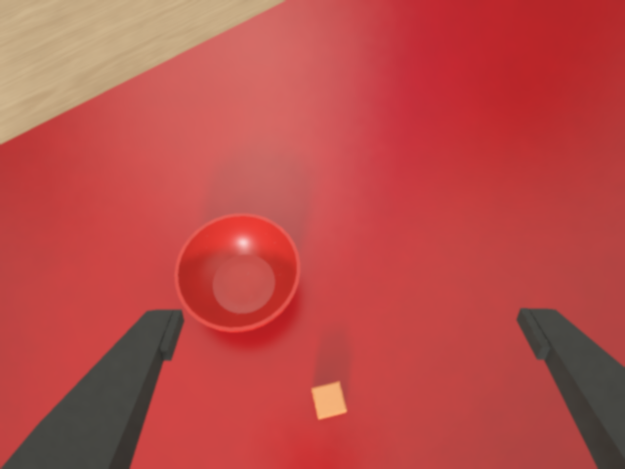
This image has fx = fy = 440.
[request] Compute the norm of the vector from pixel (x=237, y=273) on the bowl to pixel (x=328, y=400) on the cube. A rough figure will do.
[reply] approx. 15 cm
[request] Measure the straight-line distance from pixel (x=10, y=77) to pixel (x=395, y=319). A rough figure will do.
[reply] approx. 155 cm
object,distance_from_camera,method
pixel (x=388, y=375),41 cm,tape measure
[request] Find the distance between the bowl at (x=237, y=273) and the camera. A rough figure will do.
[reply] approx. 45 cm
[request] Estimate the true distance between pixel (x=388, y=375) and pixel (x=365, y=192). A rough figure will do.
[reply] approx. 20 cm
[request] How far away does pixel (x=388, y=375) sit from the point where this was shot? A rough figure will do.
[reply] 41 cm
